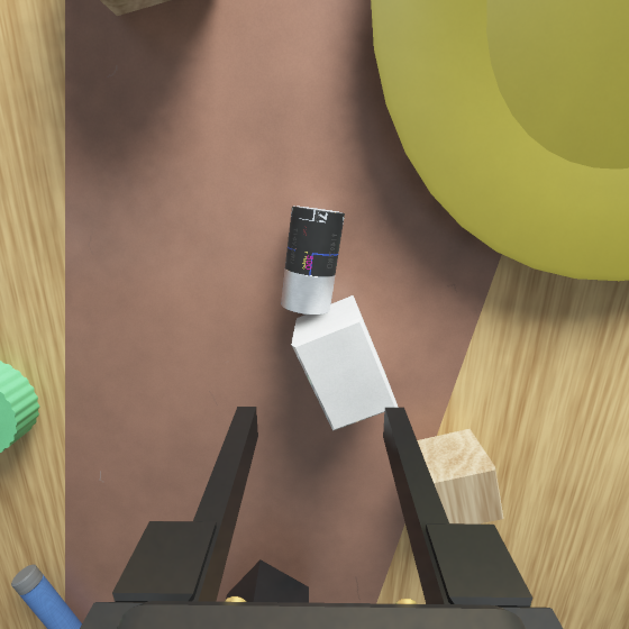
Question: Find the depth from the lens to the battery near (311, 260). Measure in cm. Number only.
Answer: 17.1

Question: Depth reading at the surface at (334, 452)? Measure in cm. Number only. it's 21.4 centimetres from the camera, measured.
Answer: 21.4

